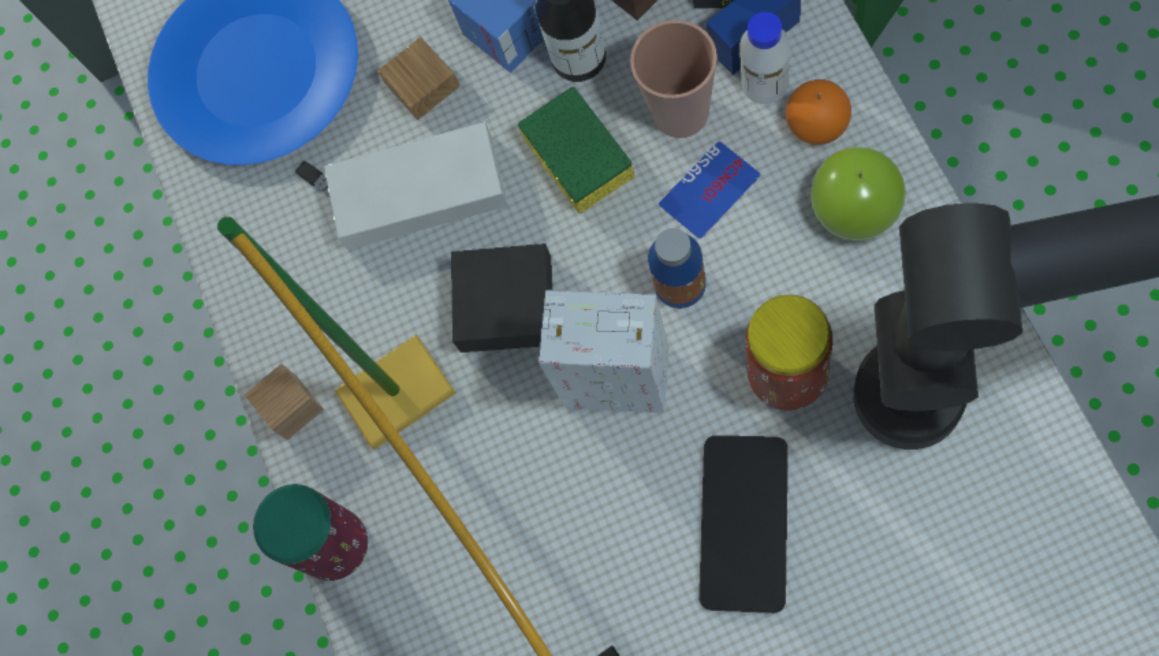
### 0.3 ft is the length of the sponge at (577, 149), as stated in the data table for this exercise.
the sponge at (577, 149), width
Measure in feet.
about 0.2 ft

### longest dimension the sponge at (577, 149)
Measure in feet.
0.3 ft

